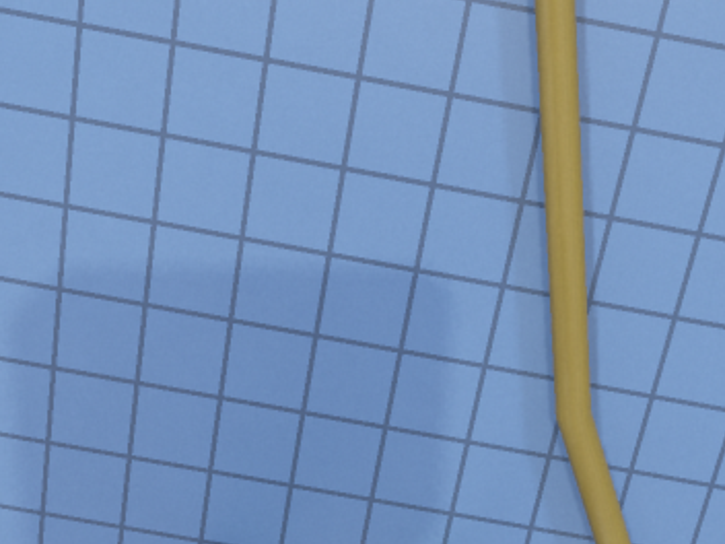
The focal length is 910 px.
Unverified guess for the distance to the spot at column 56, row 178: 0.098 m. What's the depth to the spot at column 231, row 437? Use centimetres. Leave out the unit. 13.8
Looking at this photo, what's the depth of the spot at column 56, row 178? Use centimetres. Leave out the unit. 12.8
